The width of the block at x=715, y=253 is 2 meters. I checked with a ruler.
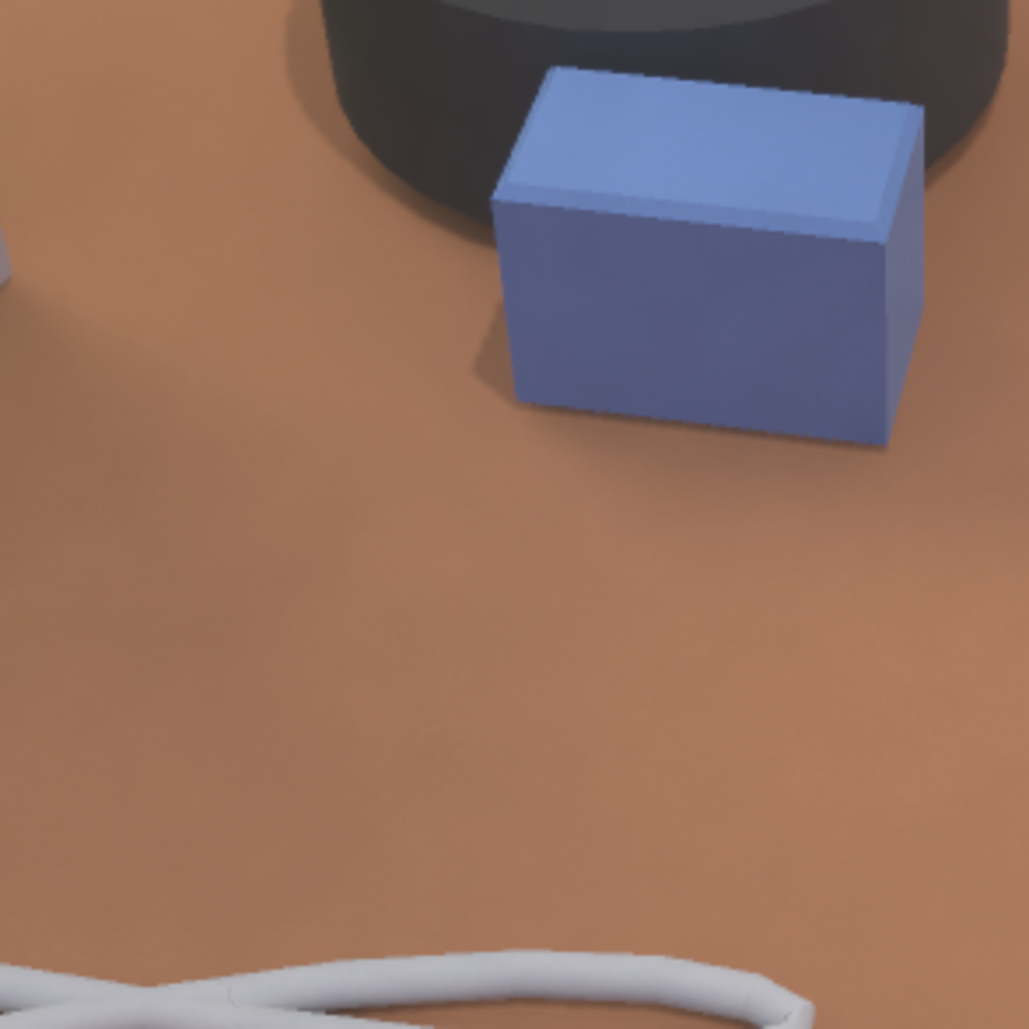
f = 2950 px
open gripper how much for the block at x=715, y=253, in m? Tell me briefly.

It looks closer to 0.041 meters, so I'd double-check that 2 meters.

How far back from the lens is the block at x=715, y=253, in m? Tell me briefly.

Roughly 0.271 meters.

